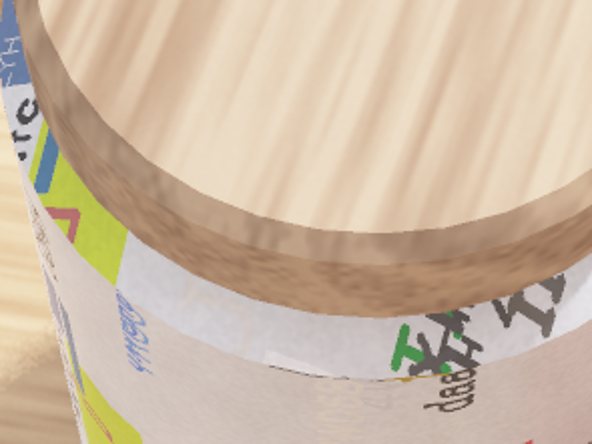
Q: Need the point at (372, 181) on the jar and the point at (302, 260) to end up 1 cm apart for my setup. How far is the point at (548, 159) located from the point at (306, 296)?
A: around 2.4 cm
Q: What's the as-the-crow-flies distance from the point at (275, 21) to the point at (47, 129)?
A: around 2.7 cm
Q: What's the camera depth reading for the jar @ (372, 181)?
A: around 24.2 cm
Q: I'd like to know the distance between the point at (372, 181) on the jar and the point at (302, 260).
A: around 0.9 cm
